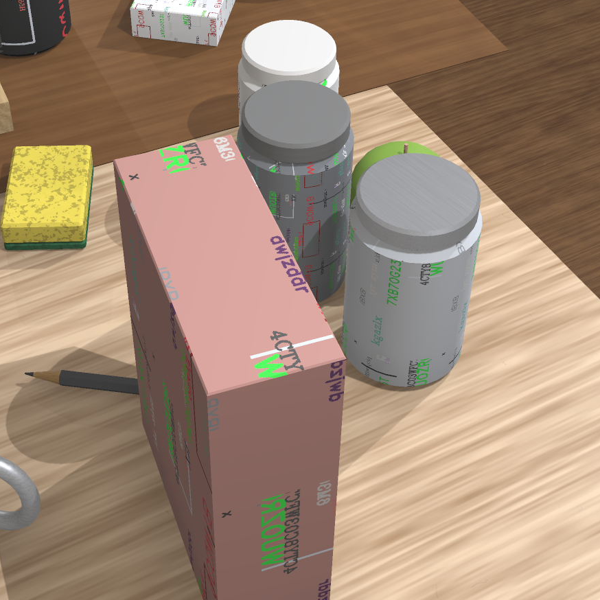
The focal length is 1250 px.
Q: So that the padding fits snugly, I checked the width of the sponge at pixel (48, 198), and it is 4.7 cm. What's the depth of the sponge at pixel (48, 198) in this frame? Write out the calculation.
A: True span = 4.7 cm (your figure)
Opposite edges: (5, 198), (91, 196)
Span in pixels = sqrt((91 - 5)^2 + (198 - 196)^2) = 86 px
Depth = focal length * true span / span in pixels = 1250 * 4.7 / 86 = 68.3 cm
